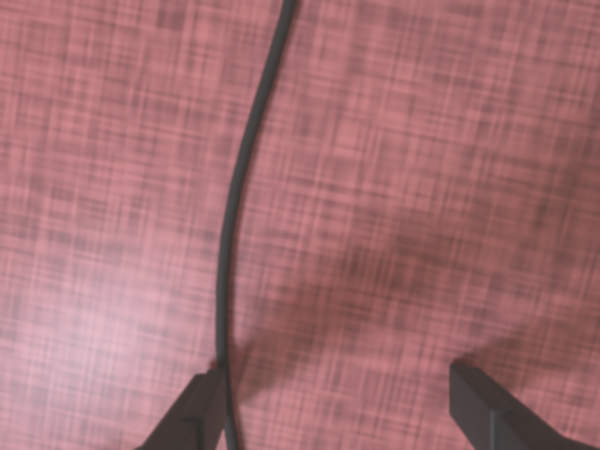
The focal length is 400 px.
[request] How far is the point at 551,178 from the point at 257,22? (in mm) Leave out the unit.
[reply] 102
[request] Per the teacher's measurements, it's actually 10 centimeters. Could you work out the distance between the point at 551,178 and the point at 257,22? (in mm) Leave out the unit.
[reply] 100
